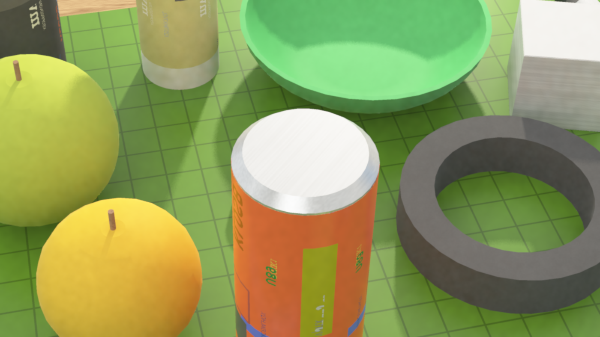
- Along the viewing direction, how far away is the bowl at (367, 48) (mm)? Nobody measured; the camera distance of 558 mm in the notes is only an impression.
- 659 mm.
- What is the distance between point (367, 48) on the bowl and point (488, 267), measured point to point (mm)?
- 185 mm.
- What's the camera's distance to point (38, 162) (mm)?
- 514 mm.
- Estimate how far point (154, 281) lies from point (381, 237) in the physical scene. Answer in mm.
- 135 mm.
